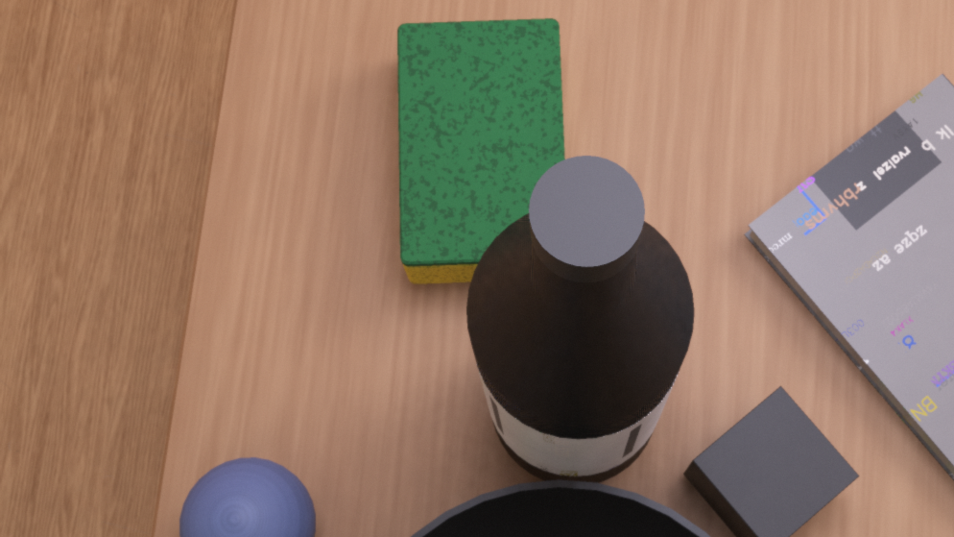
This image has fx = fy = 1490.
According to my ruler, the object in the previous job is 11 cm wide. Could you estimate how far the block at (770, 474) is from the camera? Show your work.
Actual size ≈ 5.9 cm
Edges: (719, 516), (820, 430)
Size in the image = √((820 - 719)² + (516 - 430)²) = 133 px
Depth = focal length · actual size / size in the image = 1490 · 5.9 / 133 = 66.1 cm
